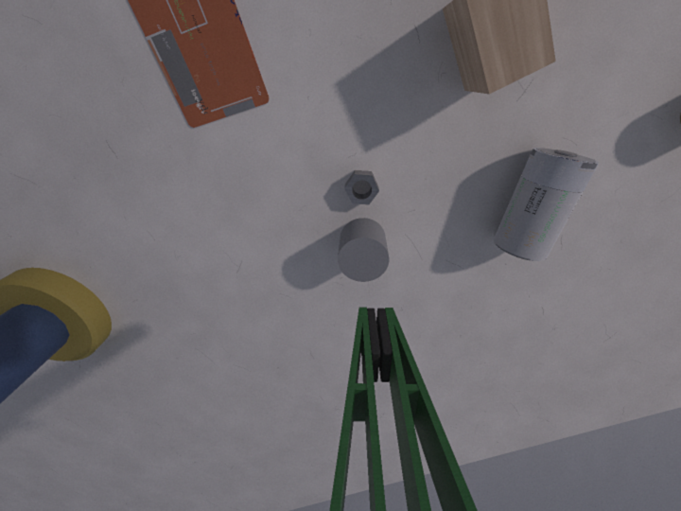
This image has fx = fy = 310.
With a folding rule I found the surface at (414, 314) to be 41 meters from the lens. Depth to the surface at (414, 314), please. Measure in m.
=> Roughly 0.259 meters. The 41 meters figure must have the wrong number or unit.
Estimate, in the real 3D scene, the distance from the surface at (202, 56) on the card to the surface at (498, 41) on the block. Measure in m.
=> 0.151 meters.
